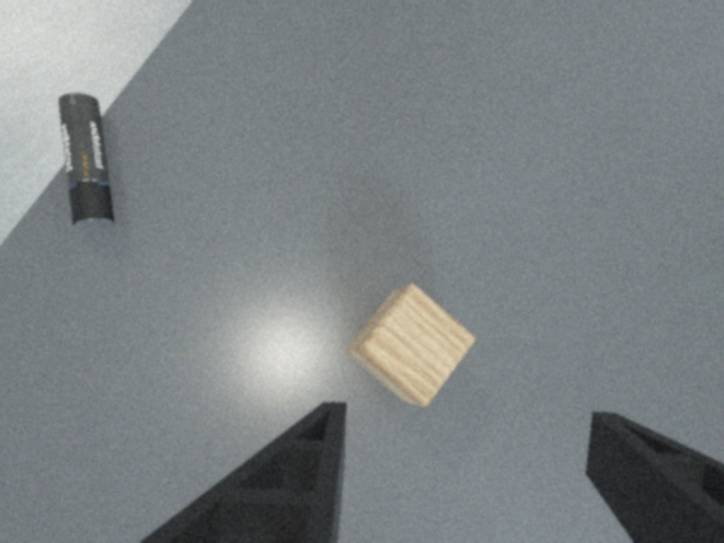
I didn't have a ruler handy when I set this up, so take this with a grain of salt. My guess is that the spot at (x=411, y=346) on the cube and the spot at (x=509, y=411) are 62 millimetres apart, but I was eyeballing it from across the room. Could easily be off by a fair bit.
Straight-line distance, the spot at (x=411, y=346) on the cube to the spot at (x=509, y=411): 69 millimetres.
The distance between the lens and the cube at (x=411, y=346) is 189 millimetres.
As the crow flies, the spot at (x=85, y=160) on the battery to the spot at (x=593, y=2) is 260 millimetres.
